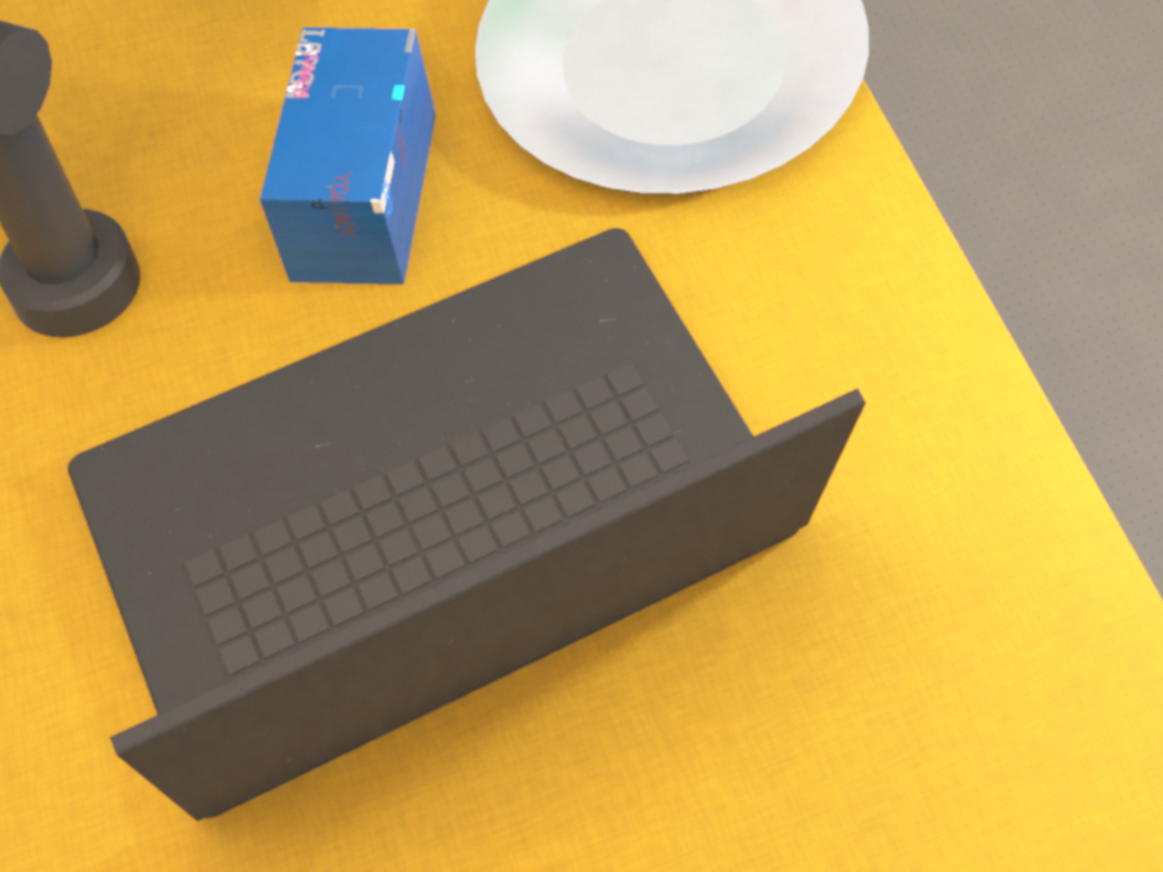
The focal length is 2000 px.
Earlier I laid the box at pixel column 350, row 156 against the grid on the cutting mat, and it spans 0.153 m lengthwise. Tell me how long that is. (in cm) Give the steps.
True size = 15.3 cm, as given
Answer: 15.3 cm
